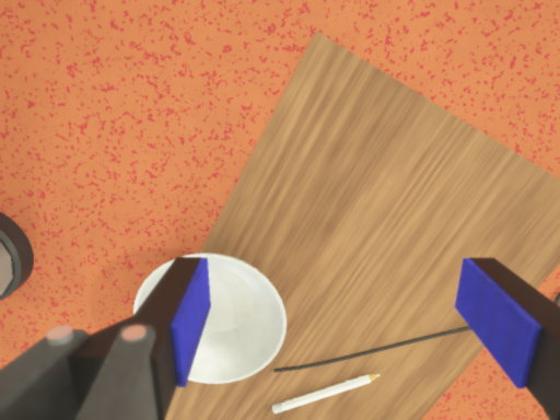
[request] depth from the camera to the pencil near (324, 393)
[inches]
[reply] 15
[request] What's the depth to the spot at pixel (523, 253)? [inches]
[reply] 13.2
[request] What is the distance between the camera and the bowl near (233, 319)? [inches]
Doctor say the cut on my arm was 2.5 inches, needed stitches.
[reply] 14.1
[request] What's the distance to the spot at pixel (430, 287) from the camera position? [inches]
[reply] 13.7
